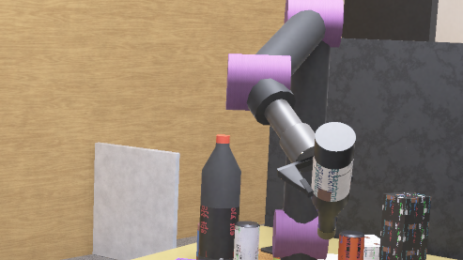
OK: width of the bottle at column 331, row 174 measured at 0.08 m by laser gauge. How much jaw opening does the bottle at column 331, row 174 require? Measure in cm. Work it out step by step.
Actual size = 8.0 cm (from the question)
No estimate is needed, so the answer is 8.0 cm.
